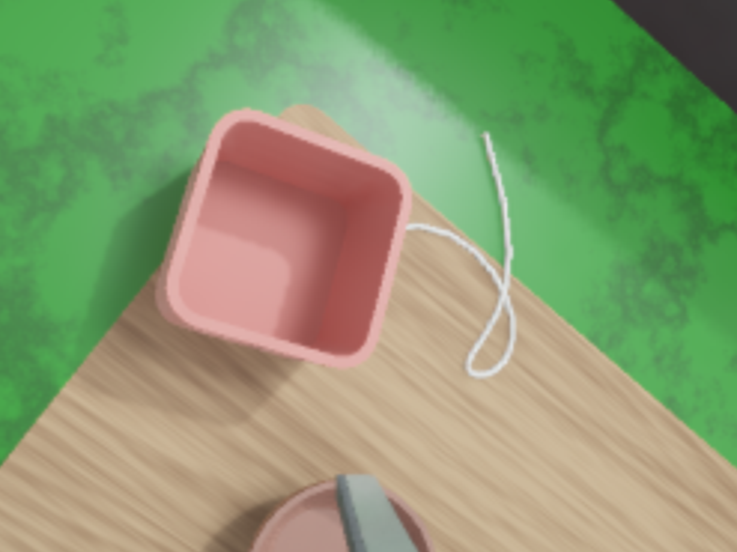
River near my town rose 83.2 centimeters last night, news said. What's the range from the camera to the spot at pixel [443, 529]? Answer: Approx. 31.9 centimeters.
